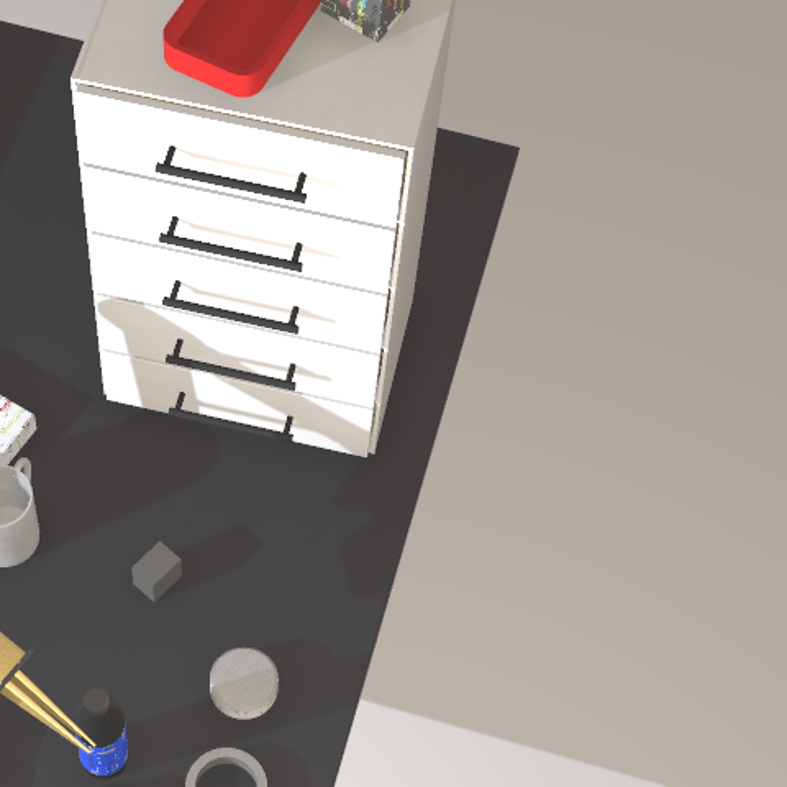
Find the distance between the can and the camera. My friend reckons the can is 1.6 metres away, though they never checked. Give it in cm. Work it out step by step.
Actual size ≈ 8.3 cm
Edges: (210, 683), (277, 683)
Size in the image = 277 - 210 = 67 px
Focal length ≈ 2050 px
Distance = focal length * actual size / size in the image = 2050 * 8.3 / 67 = 254.0 cm
